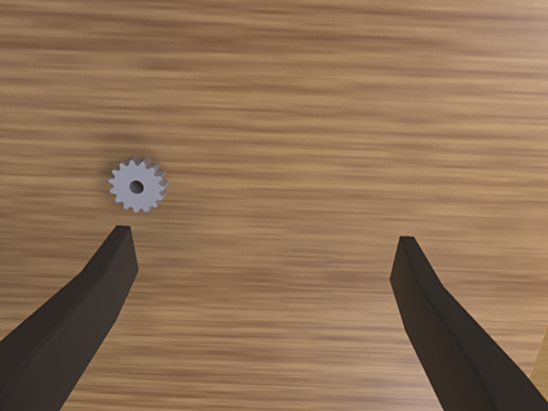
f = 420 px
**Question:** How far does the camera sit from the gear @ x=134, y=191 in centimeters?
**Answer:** approx. 17.1 cm

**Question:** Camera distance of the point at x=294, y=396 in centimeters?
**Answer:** approx. 22 cm

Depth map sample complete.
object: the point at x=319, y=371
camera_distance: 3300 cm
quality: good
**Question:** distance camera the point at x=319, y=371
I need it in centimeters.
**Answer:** 3300 cm can't be right. It looks like about 21.3 cm.

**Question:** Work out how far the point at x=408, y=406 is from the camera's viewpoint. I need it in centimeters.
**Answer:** approx. 22.2 cm

